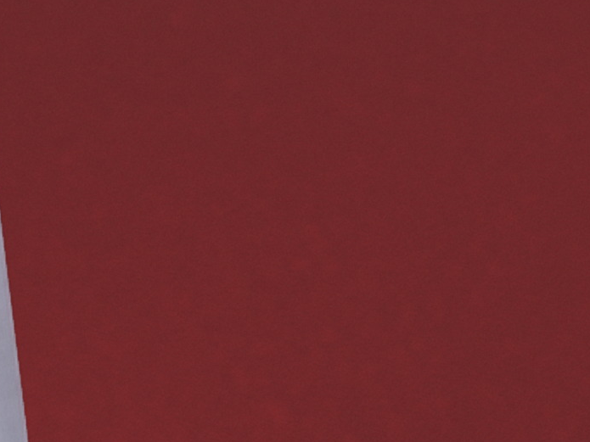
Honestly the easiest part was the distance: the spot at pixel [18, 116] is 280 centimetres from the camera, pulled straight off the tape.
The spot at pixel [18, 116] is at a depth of 280 centimetres.
